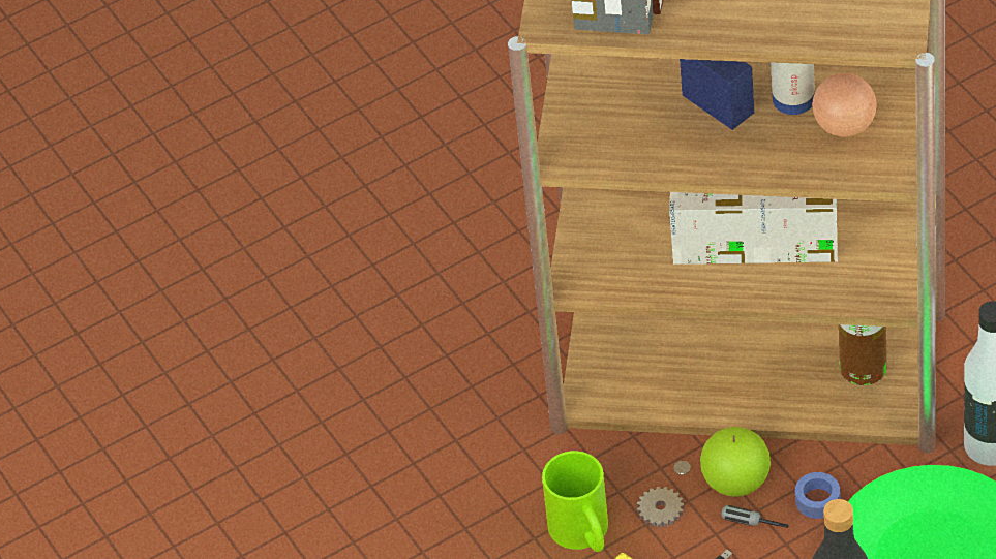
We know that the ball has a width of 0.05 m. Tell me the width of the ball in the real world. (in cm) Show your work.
True size ≈ 5.0 cm, as given
So the width is 5.0 cm.
